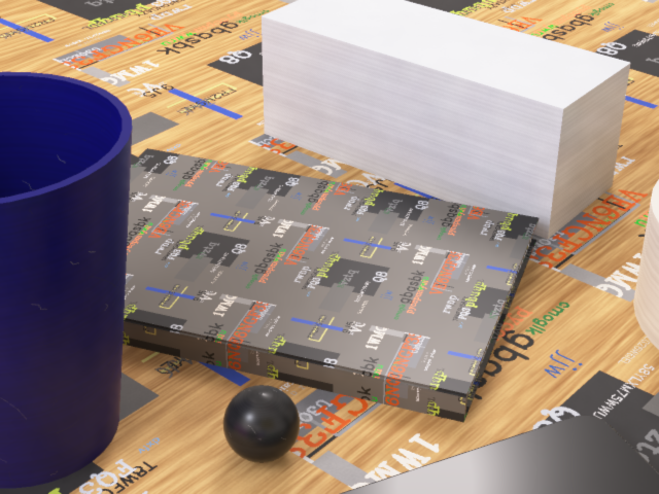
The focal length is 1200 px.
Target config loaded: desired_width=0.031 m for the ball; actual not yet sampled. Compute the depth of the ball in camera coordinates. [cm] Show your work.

True span ≈ 2.5 cm
Endpoints: (223, 424), (299, 424)
Span in pixels = 299 - 223 = 76 px
Depth = focal length × true span / span in pixels = 1200 × 2.5 / 76 = 39.5 cm
